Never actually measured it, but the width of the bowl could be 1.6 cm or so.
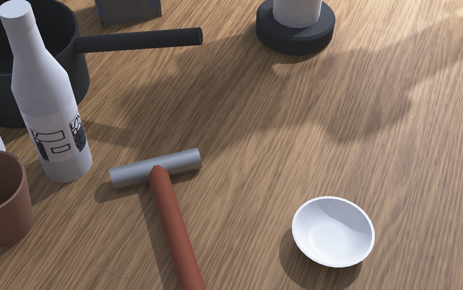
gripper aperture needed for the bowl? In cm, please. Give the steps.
Distance ≈ 59.0 cm
Edges: (292, 232), (374, 232)
Size in the image = 374 - 292 = 82 px
Focal length ≈ 530 px
Real size = distance · size in the image / focal length = 59.0 · 82 / 530 = 9.1 cm
